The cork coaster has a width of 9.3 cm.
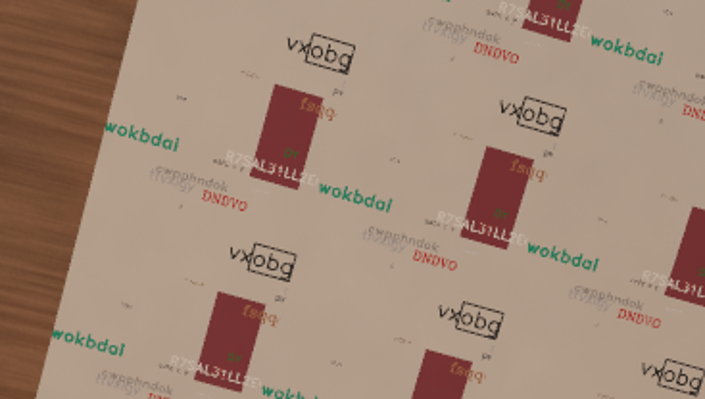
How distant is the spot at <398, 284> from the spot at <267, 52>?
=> 6.8 cm
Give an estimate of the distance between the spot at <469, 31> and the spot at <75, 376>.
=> 13.6 cm
